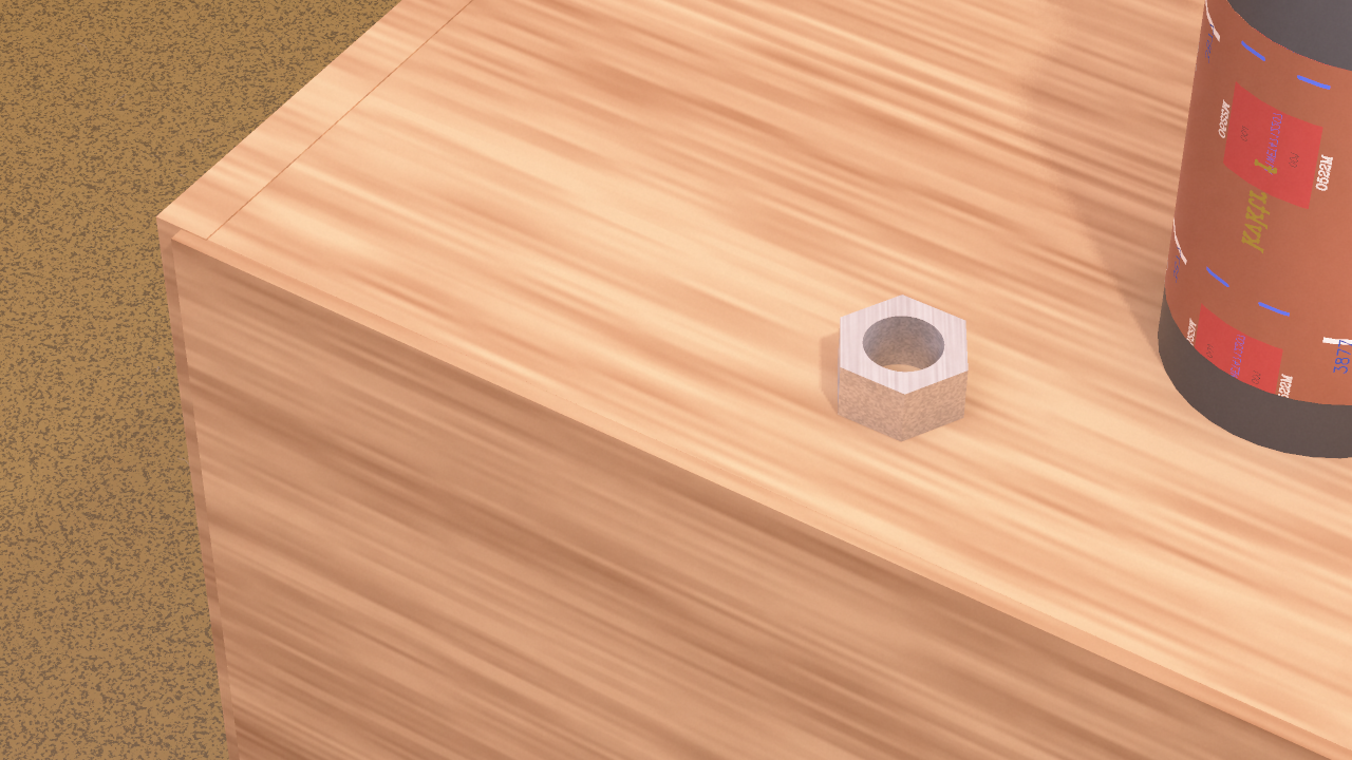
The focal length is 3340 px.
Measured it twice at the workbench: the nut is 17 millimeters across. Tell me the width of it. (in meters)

0.017 m

